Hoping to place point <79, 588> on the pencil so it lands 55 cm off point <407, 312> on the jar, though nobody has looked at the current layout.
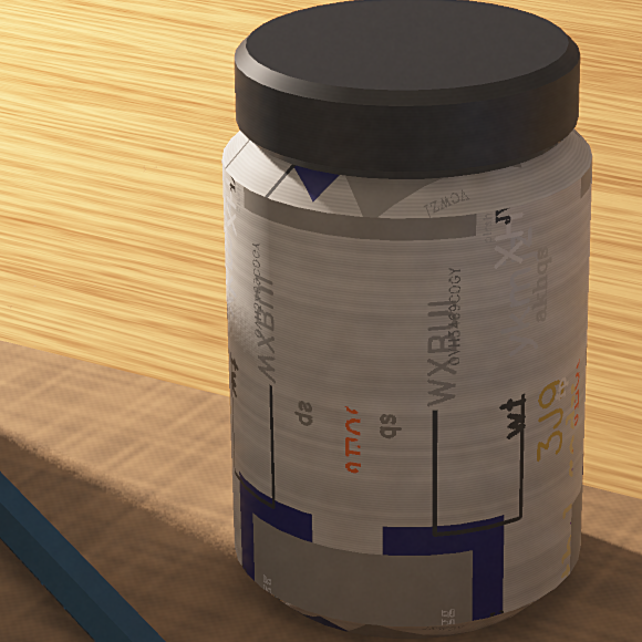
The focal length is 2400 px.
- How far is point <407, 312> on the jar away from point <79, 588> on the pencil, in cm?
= 8
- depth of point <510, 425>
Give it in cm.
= 40
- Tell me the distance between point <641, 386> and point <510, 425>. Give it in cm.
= 12
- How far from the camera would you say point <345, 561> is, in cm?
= 41
